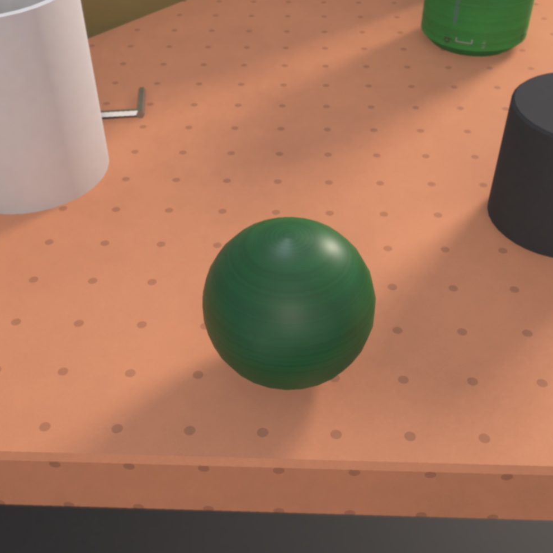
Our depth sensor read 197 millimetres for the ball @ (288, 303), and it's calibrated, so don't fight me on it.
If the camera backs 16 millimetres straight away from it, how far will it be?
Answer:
213 millimetres
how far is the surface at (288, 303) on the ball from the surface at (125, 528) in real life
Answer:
approximately 875 millimetres
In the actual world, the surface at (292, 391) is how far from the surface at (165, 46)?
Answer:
approximately 253 millimetres
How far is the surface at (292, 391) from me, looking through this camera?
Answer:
approximately 230 millimetres
